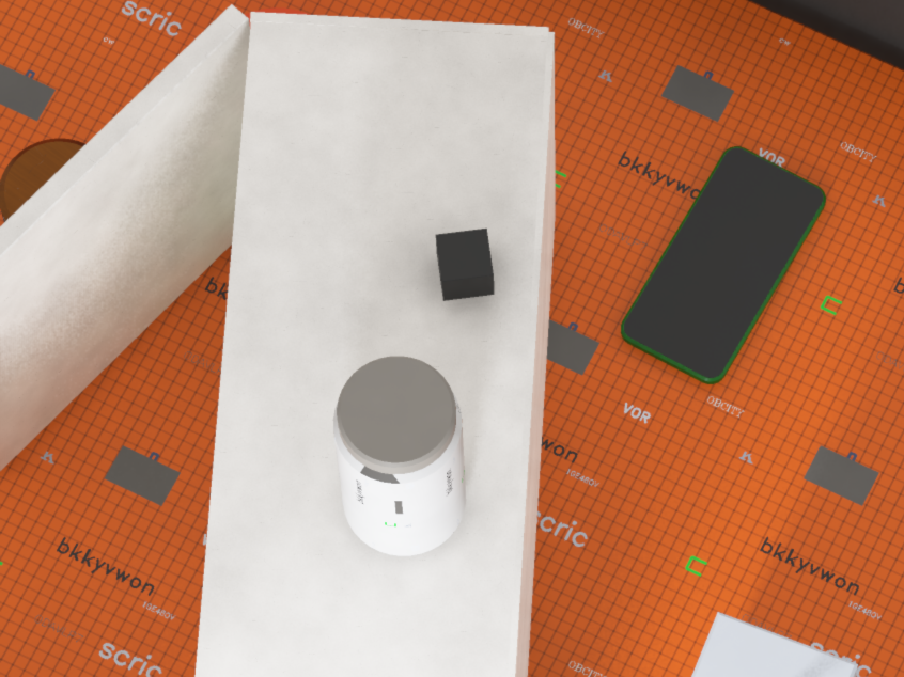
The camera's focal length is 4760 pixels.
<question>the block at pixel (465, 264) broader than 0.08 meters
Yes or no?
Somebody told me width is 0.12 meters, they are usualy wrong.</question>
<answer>No.</answer>
